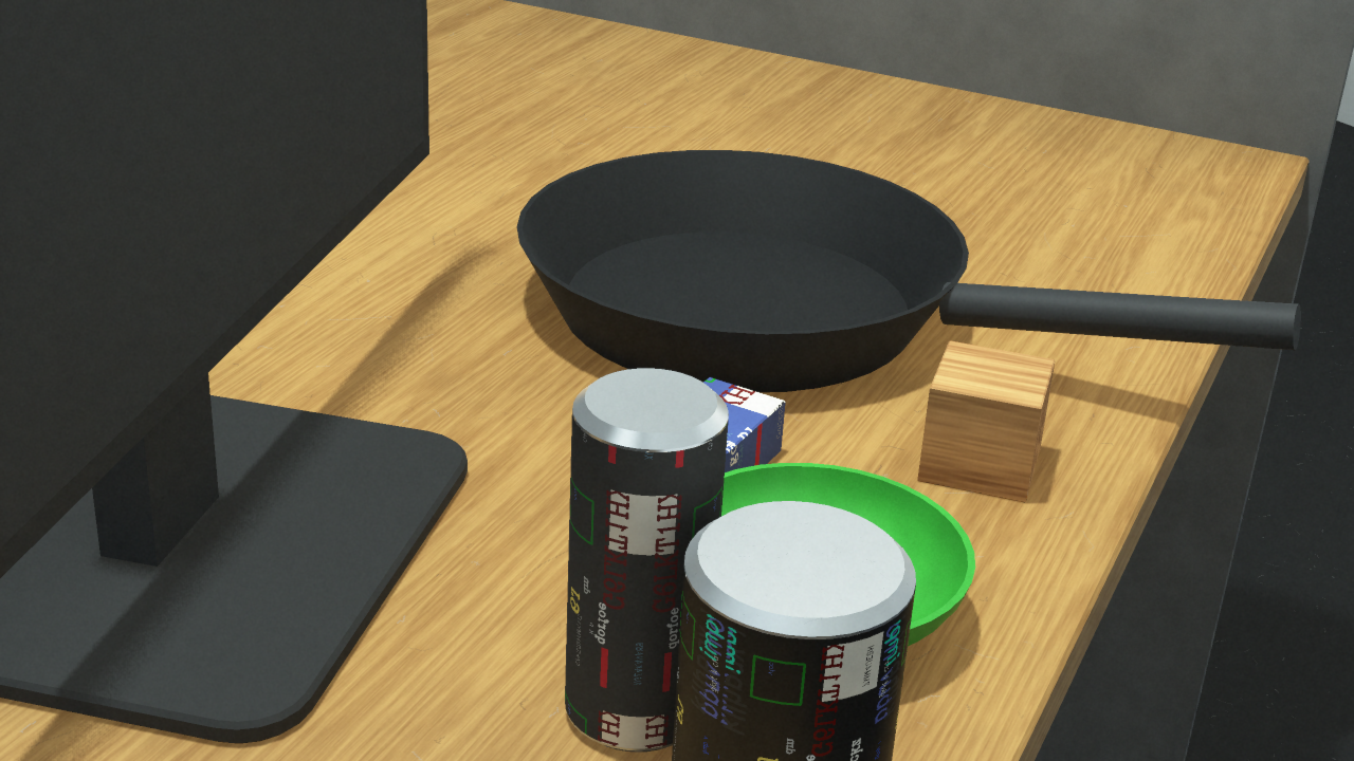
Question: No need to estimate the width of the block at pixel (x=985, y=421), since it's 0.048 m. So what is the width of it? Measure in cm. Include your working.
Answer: True span ~ 4.8 cm (from the question)
There's nothing to calculate: the width is 4.8 cm.
